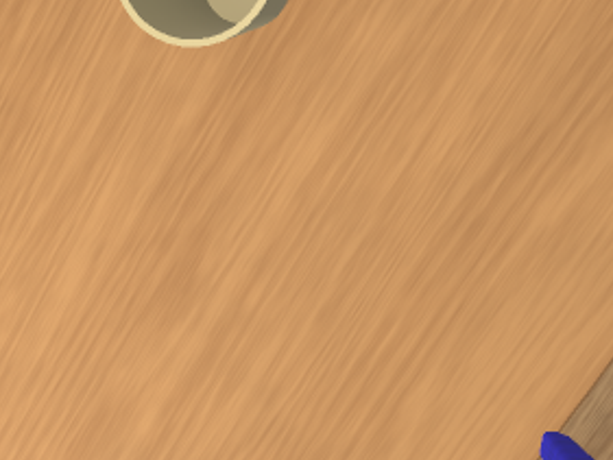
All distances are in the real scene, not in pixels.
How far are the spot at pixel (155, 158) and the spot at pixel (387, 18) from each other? around 5.6in
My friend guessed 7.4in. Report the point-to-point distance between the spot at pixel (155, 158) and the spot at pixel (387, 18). around 5.6in
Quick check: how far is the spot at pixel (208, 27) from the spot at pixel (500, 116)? around 5.9in
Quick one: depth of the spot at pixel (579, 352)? around 19in
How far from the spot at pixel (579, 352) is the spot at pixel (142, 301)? around 8.8in
